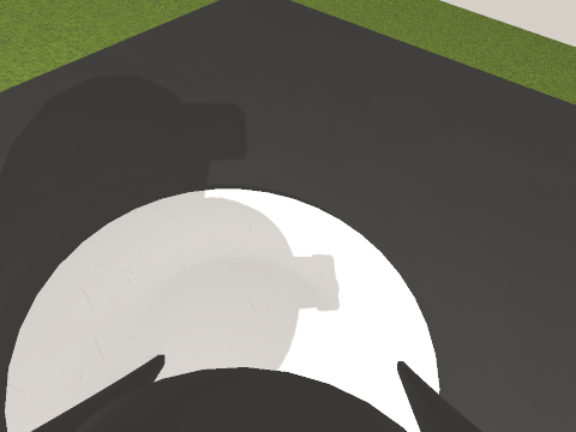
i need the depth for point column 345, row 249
275 mm
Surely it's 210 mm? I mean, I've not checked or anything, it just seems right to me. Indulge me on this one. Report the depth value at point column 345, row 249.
275 mm
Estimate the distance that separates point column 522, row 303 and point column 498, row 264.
36 mm
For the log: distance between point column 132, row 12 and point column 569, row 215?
2609 mm
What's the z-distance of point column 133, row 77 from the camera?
410 mm
